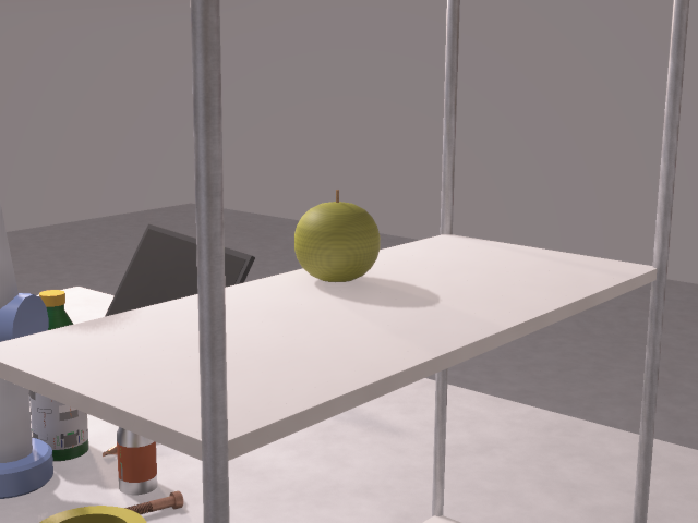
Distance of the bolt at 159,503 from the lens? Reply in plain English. Looks like 1.056 meters.
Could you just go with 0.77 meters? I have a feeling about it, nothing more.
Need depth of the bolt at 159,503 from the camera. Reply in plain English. I'd estimate 1.056 meters.
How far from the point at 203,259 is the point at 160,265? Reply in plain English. 1.231 meters or so.
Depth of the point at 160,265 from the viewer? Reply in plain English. About 1.639 meters.
